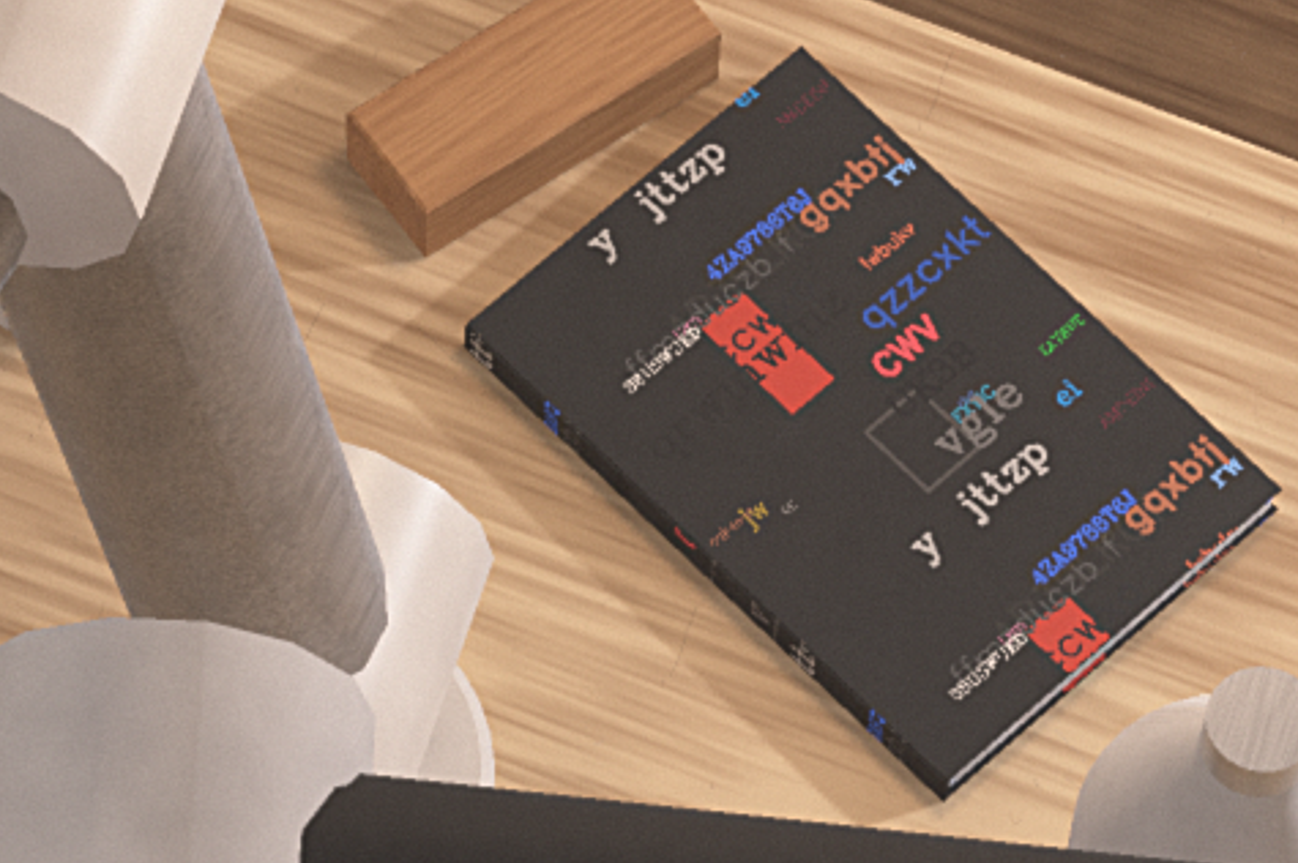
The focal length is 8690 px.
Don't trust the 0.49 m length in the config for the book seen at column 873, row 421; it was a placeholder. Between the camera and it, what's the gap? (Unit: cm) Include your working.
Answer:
Actual size ≈ 20.9 cm
Edges: (633, 190), (1116, 649)
Size in pixels = √((1116 - 633)² + (649 - 190)²) = 666 px
Depth = focal length · actual size / size in pixels = 8690 · 20.9 / 666 = 272.7 cm
